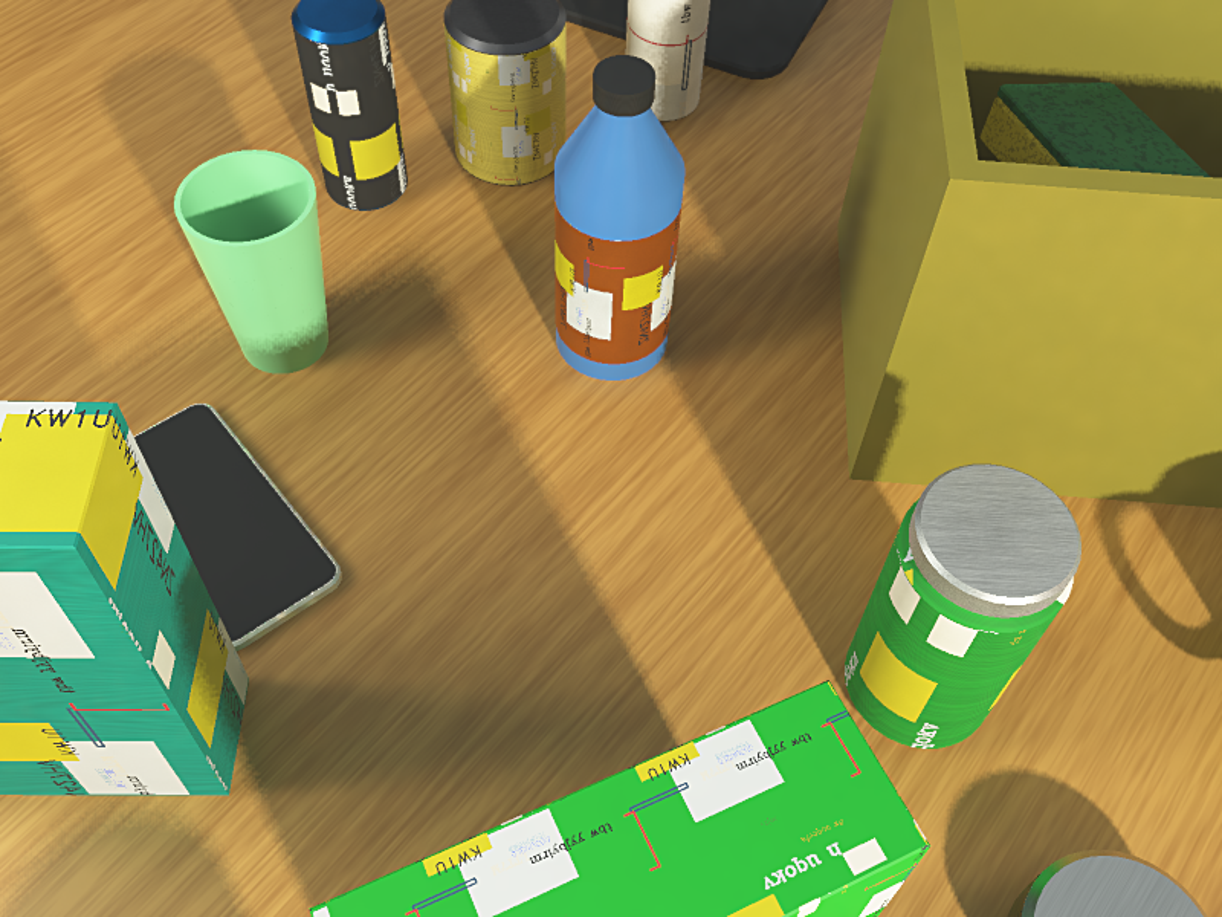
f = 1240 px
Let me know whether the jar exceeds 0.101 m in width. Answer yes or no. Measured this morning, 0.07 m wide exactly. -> no
